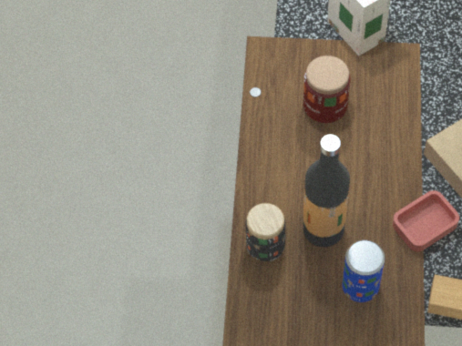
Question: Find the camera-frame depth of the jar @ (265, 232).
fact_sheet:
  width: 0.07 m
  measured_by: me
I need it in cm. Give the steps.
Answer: Physical size ~ 7.0 cm (from the question)
Opposite edges: (246, 232), (284, 232)
Size in pixels = 284 - 246 = 38 px
Focal length ~ 1150 px
Depth = focal length * physical size / size in pixels = 1150 * 7.0 / 38 = 211.8 cm
